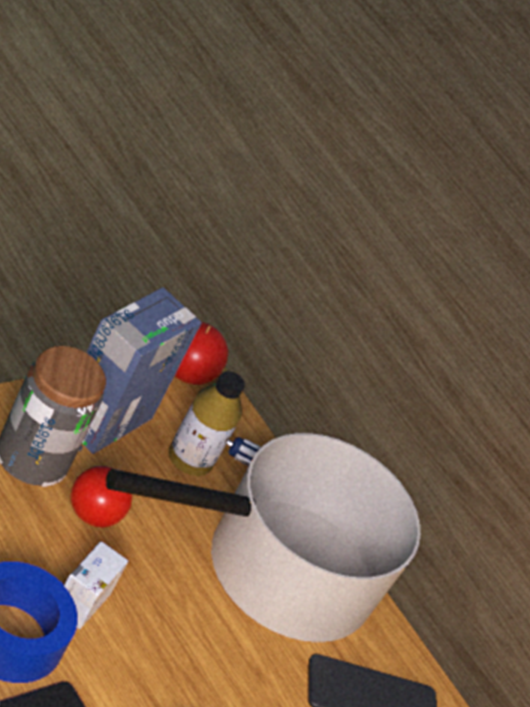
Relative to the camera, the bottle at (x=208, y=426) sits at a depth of 7 ft.
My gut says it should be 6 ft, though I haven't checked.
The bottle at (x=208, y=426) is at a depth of 7 ft.
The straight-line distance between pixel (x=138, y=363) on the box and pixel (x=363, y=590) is 1 ft.
